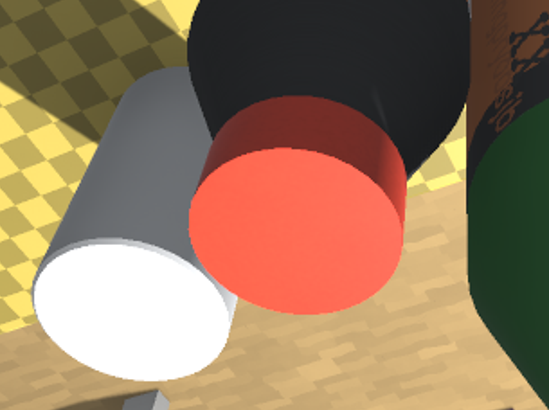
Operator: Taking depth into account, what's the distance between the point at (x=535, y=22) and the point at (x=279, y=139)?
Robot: It comes to 0.083m.
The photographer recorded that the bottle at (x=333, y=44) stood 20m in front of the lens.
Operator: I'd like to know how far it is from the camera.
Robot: It looks closer to 0.148m, so I'd double-check that 20m.
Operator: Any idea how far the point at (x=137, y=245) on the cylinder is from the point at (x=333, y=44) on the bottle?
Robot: Somewhere around 0.103m.
